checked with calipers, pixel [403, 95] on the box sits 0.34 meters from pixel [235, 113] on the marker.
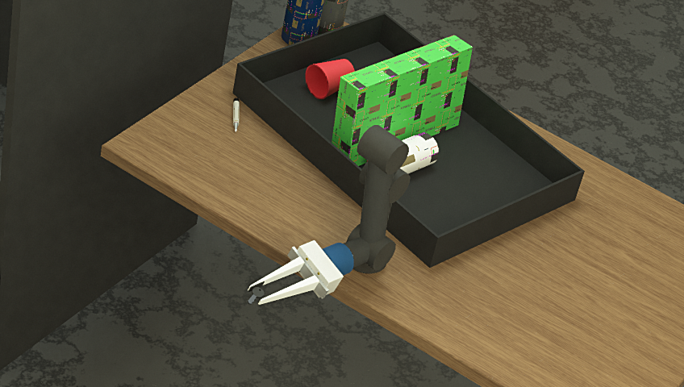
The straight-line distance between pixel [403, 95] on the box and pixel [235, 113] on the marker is 0.34 meters.
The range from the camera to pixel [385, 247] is 3.27 meters.
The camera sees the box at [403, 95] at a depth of 3.55 meters.
